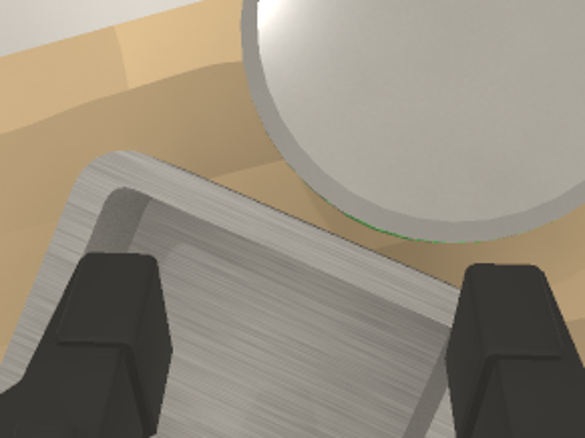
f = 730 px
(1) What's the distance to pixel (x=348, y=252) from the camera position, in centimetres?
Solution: 14.5 cm.
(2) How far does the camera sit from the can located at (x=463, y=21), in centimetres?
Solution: 13.9 cm.
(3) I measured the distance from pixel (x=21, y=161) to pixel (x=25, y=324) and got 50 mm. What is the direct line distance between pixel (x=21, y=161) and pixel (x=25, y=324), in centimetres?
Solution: 5 cm.
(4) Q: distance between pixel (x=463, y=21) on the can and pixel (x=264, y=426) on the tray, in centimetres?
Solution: 10 cm.
